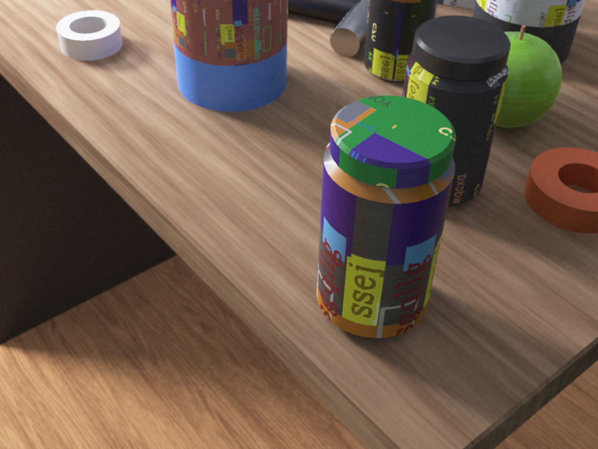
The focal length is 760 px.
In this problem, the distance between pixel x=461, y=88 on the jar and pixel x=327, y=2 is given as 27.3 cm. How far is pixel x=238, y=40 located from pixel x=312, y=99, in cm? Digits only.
8.4

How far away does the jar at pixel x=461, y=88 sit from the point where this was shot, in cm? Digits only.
43.8

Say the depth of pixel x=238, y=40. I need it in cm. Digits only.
54.3

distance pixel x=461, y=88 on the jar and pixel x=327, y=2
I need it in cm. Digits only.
27.3

